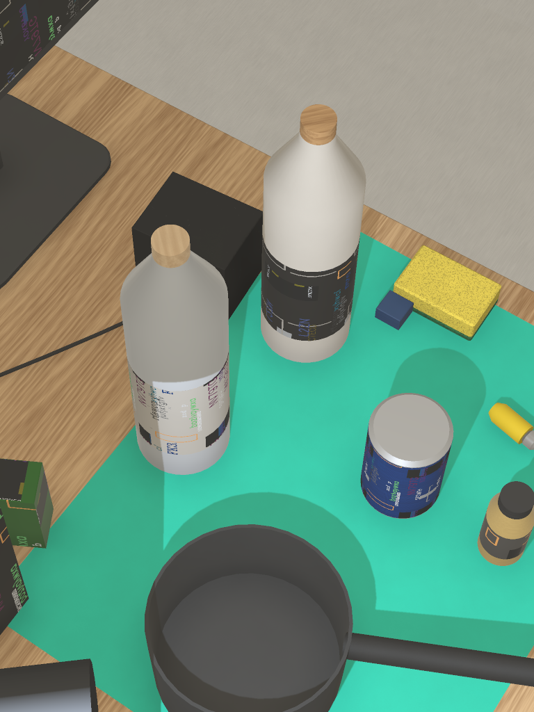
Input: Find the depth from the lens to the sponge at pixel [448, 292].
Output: 1.48m
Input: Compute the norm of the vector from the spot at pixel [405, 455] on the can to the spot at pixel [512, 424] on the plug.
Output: 0.16m
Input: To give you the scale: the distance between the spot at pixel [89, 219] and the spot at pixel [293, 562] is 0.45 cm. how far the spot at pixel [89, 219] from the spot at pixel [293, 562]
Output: It looks closer to 0.45m, so I'd double-check that 0.45 cm.
